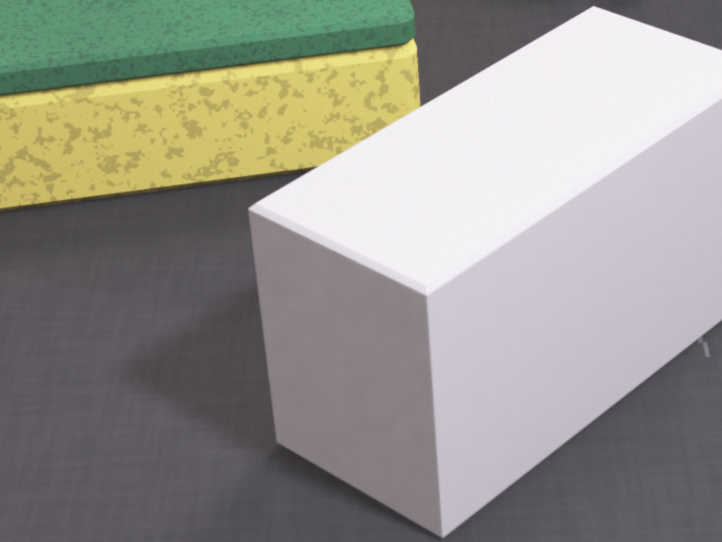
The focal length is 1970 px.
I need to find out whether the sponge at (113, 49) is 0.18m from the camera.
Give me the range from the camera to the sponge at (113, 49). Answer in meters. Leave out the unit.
0.35
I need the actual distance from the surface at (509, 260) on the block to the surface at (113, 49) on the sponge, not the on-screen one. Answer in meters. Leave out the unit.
0.11
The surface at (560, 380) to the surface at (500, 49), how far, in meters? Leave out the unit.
0.13
